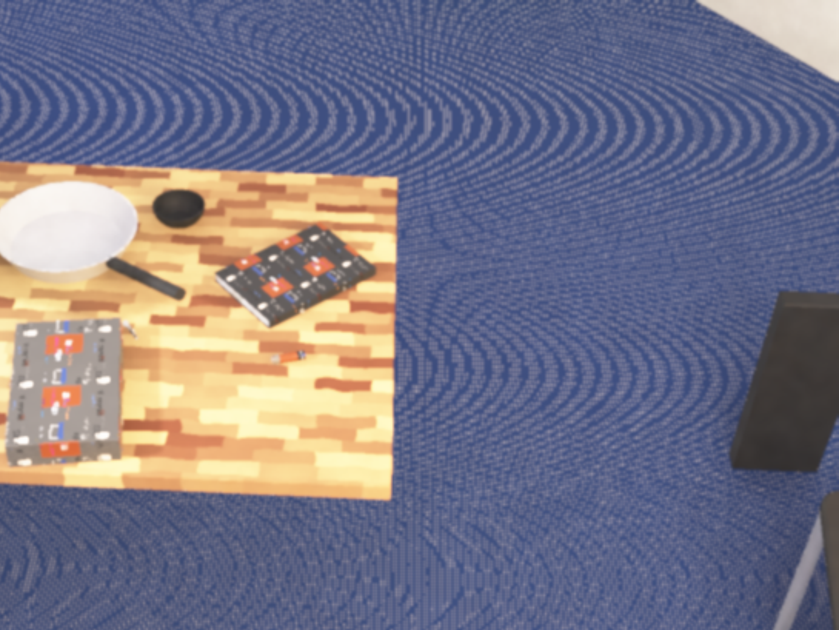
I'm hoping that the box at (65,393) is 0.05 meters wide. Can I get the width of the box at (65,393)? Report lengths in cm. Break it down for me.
Depth ≈ 204.5 cm
Edge pixels: (10, 392), (122, 392)
Span in the image = 122 − 10 = 112 px
Focal length ≈ 1410 px
Physical span = depth × span in the image ÷ focal length = 204.5 × 112 ÷ 1410 = 16.2 cm
